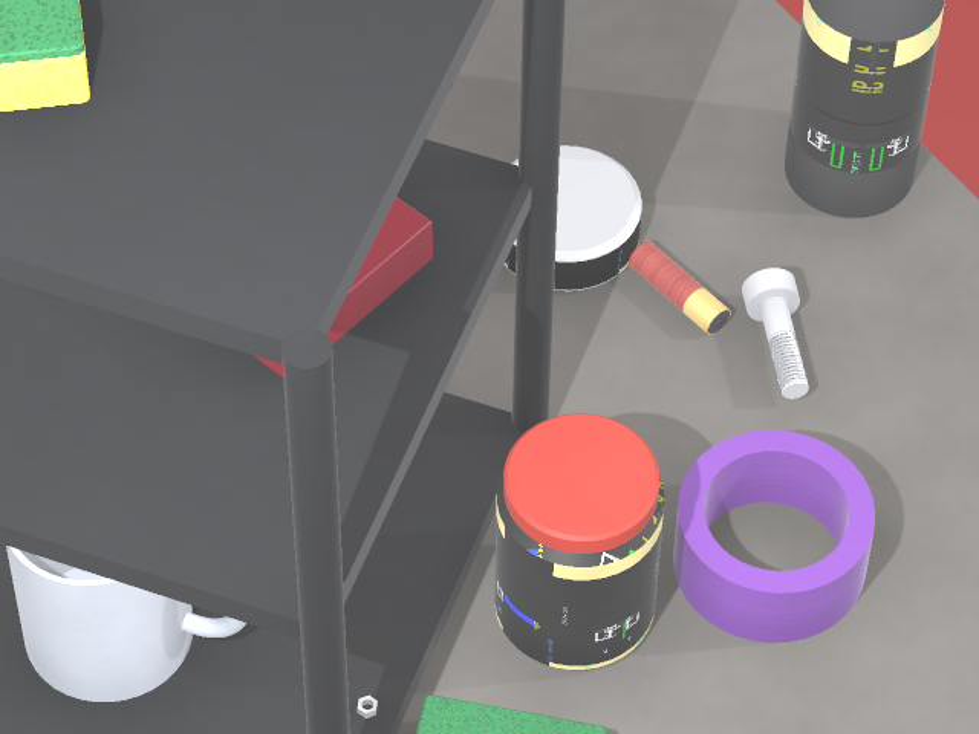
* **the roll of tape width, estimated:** 0.3 feet
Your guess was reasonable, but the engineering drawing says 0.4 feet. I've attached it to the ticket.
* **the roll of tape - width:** 0.4 feet
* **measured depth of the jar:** 6.6 feet
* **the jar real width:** 0.3 feet
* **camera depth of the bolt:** 7.5 feet
